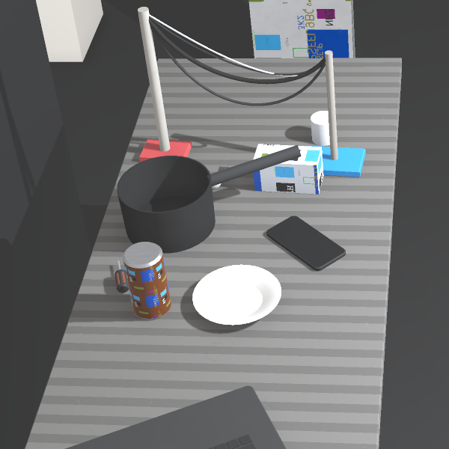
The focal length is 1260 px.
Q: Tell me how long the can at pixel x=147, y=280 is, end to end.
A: 0.13 m.
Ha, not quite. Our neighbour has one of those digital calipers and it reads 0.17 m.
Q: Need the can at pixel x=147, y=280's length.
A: 0.17 m.
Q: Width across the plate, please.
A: 0.19 m.
